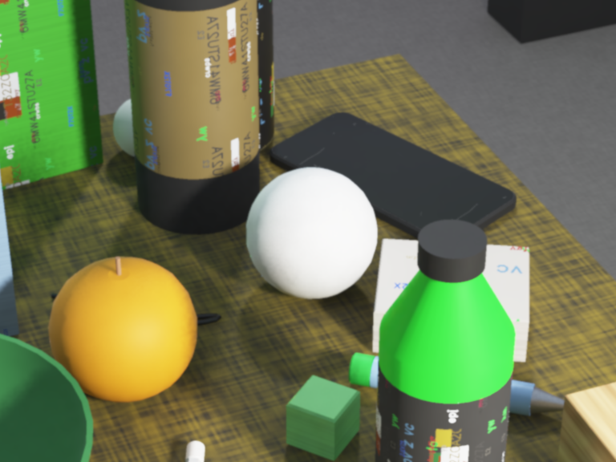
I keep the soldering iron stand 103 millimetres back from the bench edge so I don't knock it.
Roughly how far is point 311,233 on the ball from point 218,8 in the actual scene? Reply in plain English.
Measured in 3D, the distance from point 311,233 on the ball to point 218,8 is 137 millimetres.
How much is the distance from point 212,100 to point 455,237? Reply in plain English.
The direct distance between point 212,100 and point 455,237 works out to 282 millimetres.
